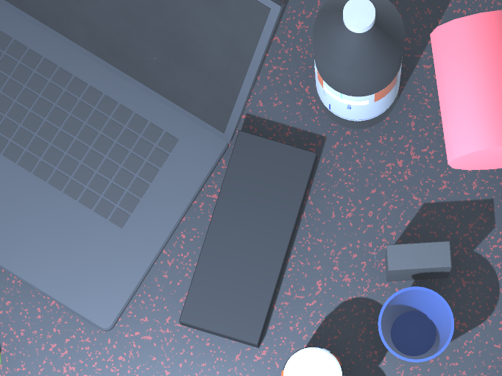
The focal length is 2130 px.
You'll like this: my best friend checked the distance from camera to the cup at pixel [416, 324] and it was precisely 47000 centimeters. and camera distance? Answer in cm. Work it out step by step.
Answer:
47000 centimeters can't be right, so I'll go by the picture.
True size ≈ 7.6 cm
Edge pixels: (378, 324), (453, 324)
Apparent size = 453 - 378 = 75 px
Distance from the camera = focal length * true size / apparent size = 2130 * 7.6 / 75 = 215.8 cm
